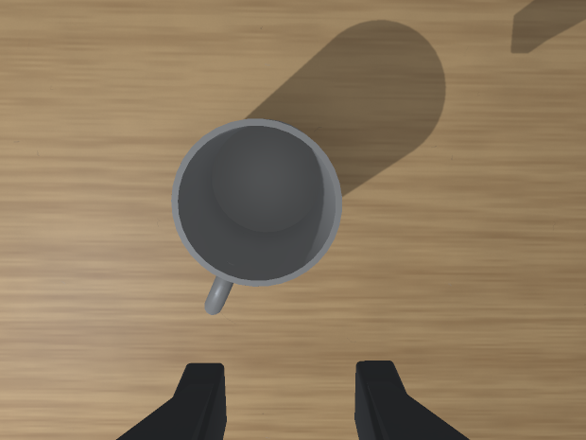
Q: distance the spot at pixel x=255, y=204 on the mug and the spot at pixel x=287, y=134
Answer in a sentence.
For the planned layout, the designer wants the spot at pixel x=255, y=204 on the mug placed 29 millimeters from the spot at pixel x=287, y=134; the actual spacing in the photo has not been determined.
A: I'd say 52 millimeters.
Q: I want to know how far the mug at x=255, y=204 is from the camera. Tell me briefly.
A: Maybe 296 millimeters.
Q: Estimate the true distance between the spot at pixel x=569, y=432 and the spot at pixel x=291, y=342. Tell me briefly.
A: About 235 millimeters apart.
